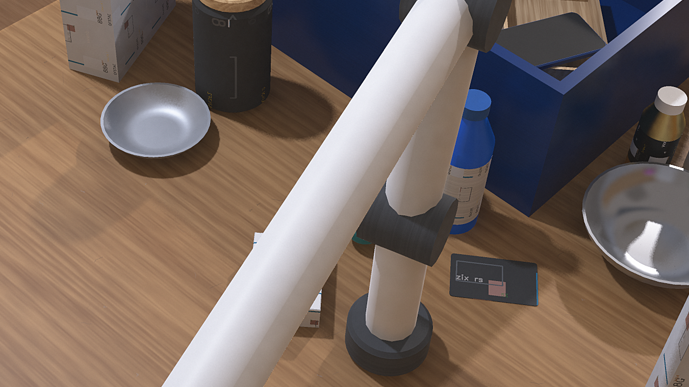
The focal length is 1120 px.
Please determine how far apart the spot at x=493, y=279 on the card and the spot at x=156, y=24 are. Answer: ~51 cm.
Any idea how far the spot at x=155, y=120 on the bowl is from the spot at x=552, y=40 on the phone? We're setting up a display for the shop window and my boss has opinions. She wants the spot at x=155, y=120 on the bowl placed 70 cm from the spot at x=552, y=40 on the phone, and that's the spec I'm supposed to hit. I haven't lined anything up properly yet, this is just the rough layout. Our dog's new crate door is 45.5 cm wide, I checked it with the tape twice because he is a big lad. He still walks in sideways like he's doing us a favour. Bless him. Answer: ~45.3 cm.
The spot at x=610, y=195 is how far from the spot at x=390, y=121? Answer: ~53.6 cm.
